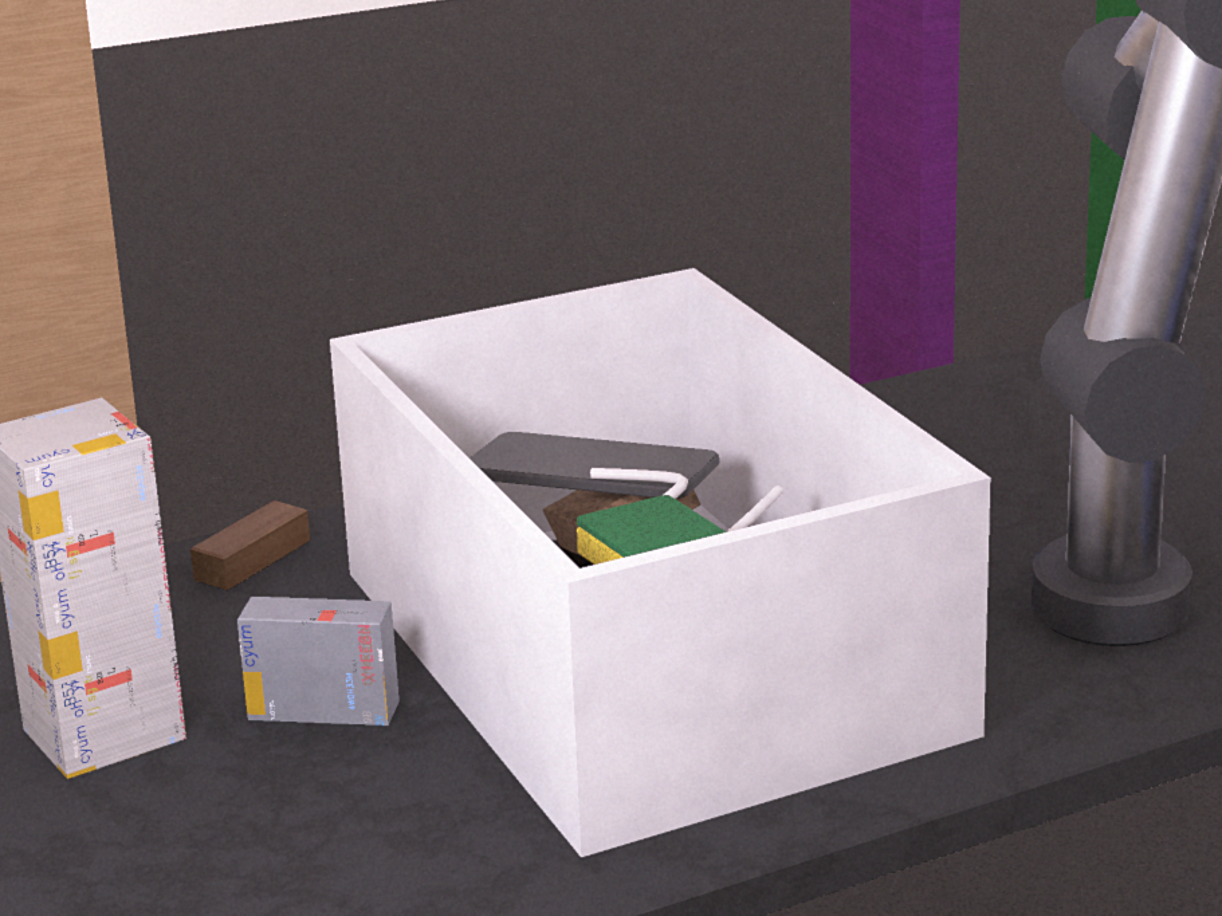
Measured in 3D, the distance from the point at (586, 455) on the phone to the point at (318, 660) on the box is 0.2 meters.
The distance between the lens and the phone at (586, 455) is 1.7 meters.
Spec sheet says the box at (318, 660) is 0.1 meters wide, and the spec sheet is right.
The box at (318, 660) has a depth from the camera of 1.7 meters.
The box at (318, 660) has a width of 0.1 meters.
